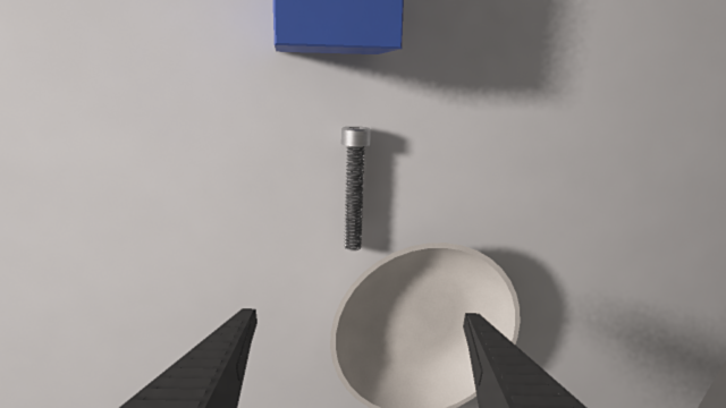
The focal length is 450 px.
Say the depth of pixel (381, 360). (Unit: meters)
0.276 m

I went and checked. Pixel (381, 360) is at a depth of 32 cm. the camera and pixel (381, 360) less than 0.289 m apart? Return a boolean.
False

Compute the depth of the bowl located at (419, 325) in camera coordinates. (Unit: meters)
0.319 m

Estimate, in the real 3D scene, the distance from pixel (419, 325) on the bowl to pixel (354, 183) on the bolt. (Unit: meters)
0.119 m

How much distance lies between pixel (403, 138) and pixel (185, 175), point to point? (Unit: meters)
0.135 m

